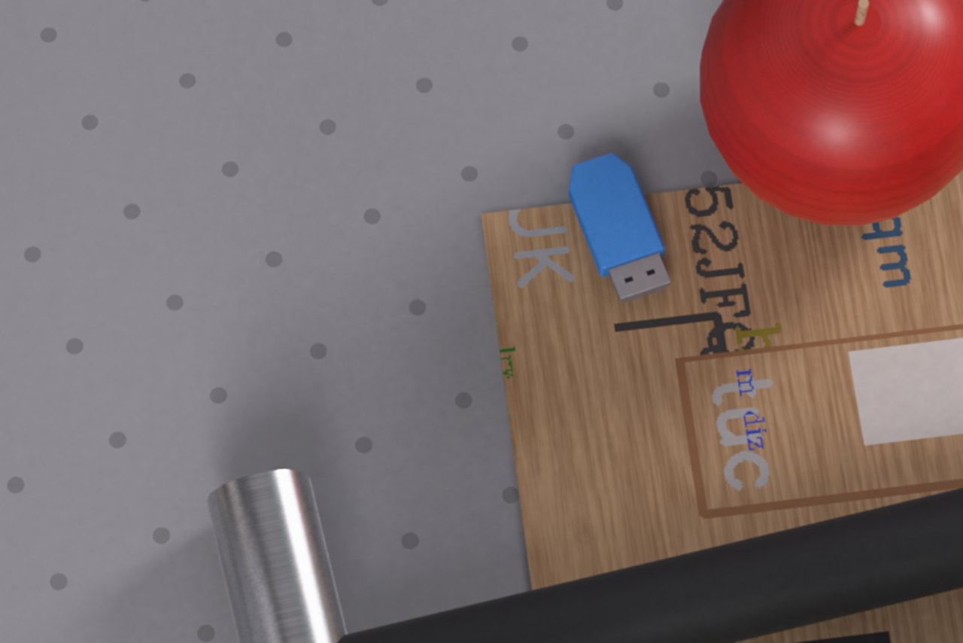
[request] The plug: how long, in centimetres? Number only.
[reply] 4
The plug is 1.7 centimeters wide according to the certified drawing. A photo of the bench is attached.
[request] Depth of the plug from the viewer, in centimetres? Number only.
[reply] 82.7
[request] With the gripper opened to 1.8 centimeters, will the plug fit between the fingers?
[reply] Yes.
